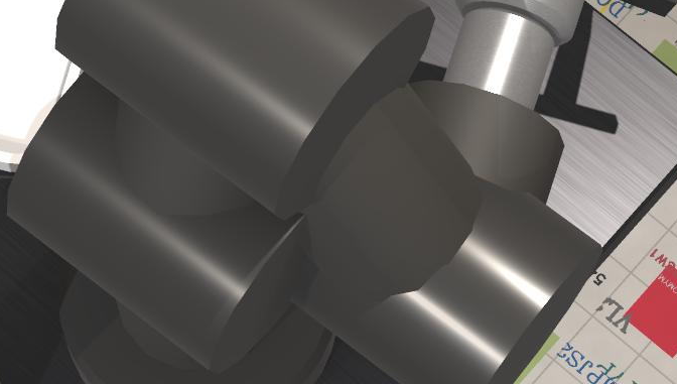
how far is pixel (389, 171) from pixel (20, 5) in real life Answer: 13 in
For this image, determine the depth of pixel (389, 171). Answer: 40.1 in
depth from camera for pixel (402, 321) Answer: 42 in
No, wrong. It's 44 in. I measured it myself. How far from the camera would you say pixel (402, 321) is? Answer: 44 in
